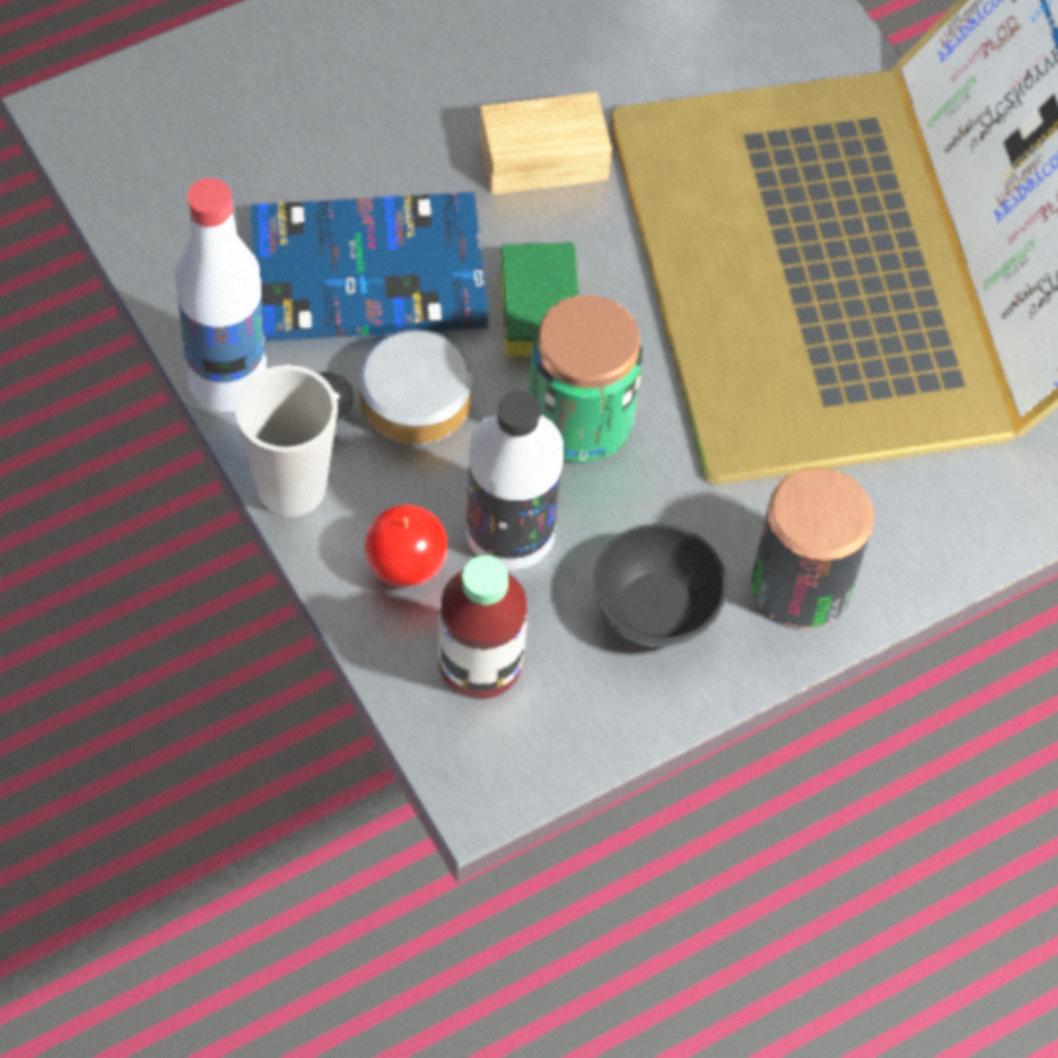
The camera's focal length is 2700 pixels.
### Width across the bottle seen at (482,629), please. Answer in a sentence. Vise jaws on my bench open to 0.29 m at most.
The width across the bottle seen at (482,629) works out to 0.06 m.

